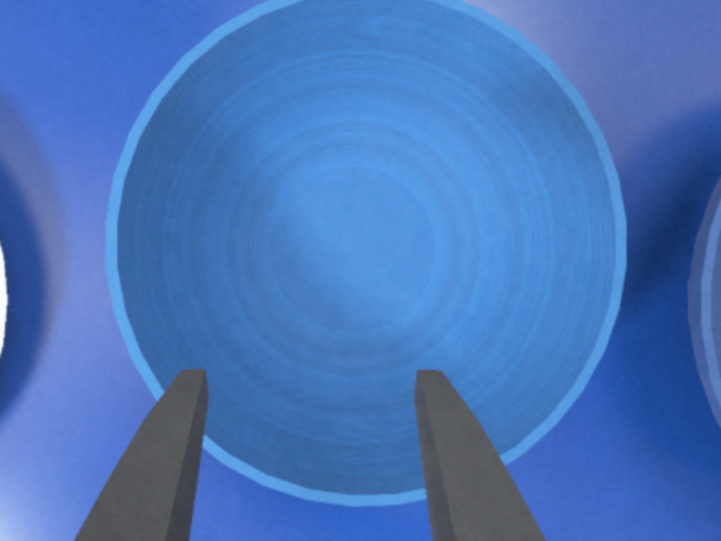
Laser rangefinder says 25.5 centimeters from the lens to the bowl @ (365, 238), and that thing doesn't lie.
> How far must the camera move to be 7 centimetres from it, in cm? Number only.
18.5
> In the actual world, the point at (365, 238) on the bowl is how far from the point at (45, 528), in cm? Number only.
14.9
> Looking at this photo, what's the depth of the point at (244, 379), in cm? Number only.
23.2
